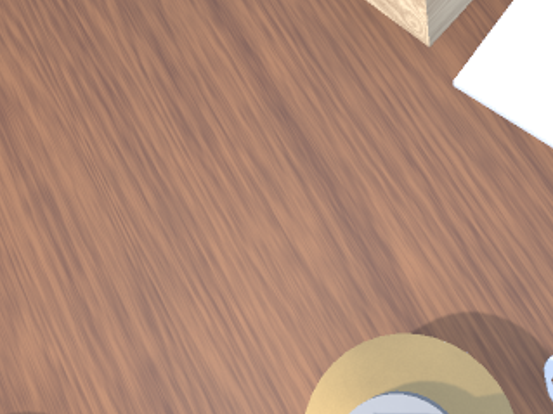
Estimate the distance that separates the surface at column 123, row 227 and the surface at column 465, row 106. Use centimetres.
16 cm or so.
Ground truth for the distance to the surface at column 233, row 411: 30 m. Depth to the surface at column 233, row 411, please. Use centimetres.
30 m can't be right. It looks like about 30 cm.
